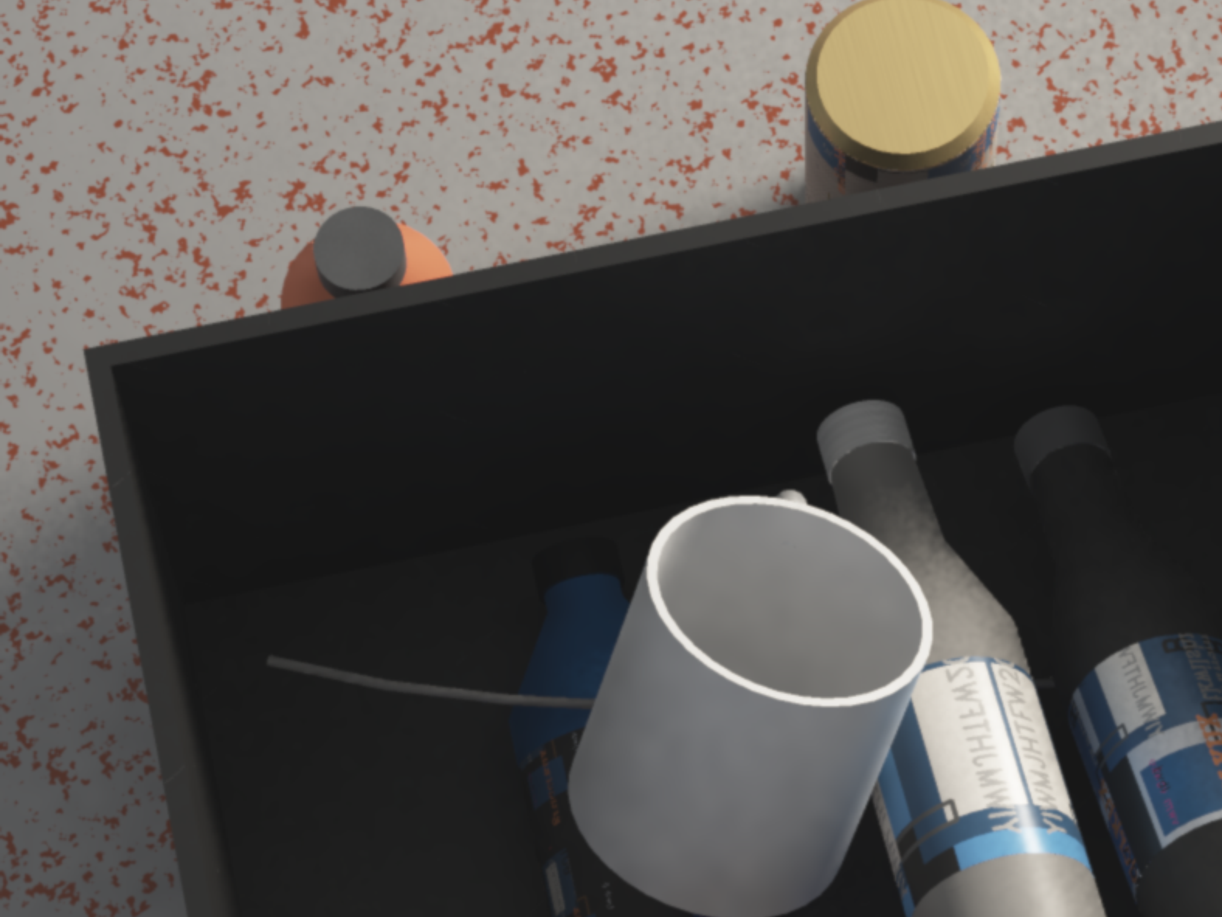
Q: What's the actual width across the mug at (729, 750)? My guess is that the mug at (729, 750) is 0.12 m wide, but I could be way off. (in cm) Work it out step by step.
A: Depth ~ 173.3 cm
Edge pixels: (614, 649), (883, 761)
Apparent span = sqrt((883 - 614)**2 + (761 - 649)**2) = 291 px
Focal length ~ 5580 px
Real span = depth * apparent span / focal length = 173.3 * 291 / 5580 = 9.0 cm
